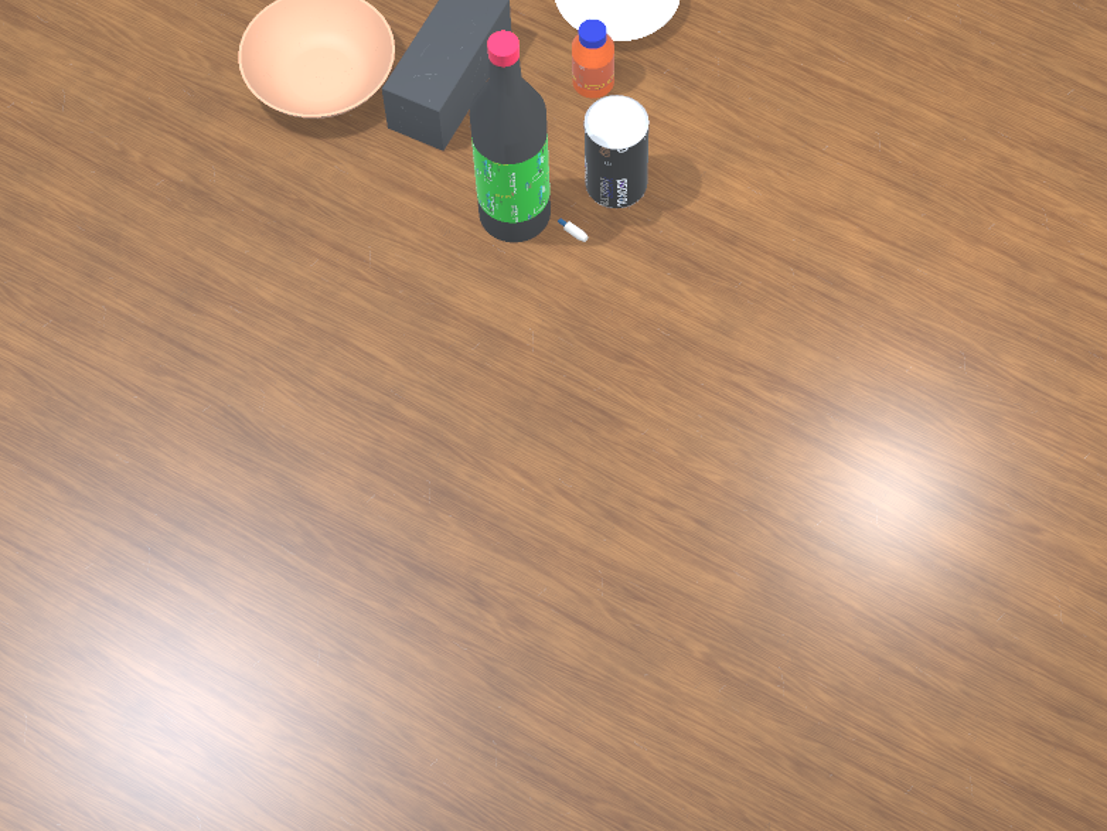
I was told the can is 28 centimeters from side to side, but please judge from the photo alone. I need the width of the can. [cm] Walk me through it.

Distance from the camera: about 238.5 cm
Endpoints: (585, 151), (647, 151)
Size in pixels = 647 - 585 = 62 px
Focal length: about 2330 px
Physical size = distance from the camera * size in pixels / focal length = 238.5 * 62 / 2330 = 6.3 cm
